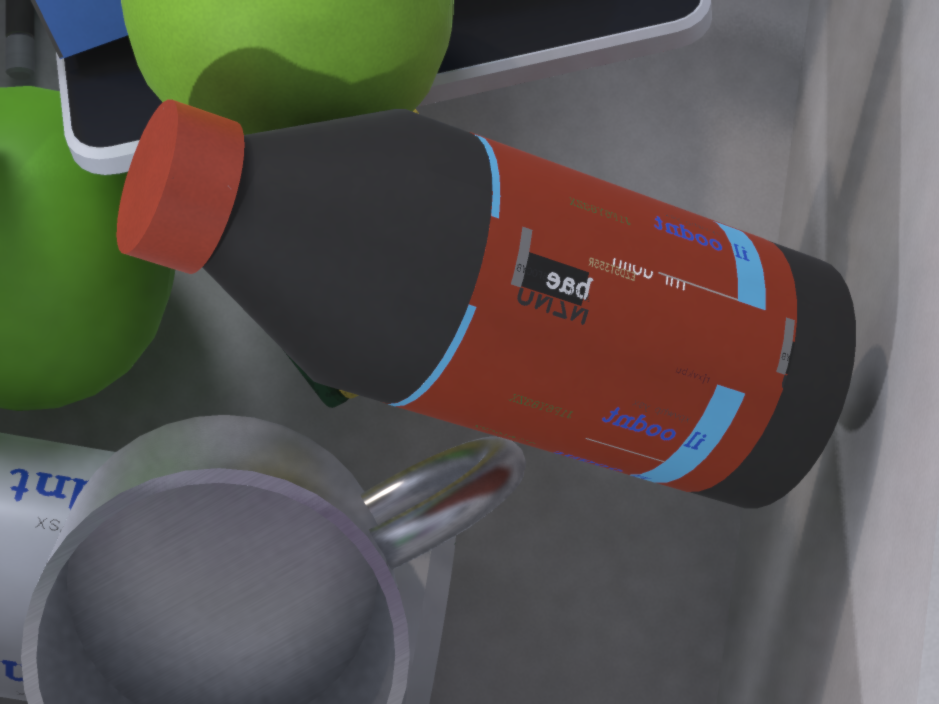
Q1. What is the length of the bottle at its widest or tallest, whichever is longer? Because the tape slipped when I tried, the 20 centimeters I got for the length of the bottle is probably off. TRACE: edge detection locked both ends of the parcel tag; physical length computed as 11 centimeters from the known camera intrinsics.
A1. 14.9 centimeters

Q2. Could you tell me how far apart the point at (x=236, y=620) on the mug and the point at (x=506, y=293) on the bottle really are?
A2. 14.8 centimeters

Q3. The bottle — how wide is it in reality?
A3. 5.4 centimeters

